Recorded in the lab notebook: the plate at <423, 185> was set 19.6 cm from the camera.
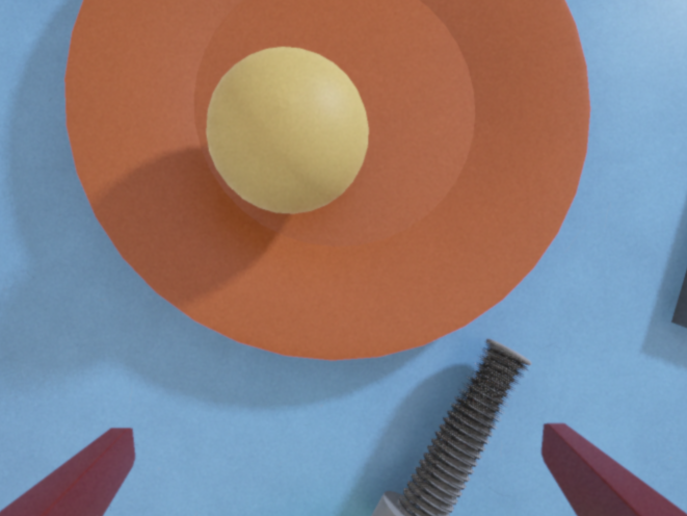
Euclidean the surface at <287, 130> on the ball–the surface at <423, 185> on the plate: 8 cm
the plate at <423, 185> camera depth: 19.6 cm
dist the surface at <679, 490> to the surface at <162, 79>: 28.9 cm
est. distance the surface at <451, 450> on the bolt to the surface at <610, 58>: 19.1 cm
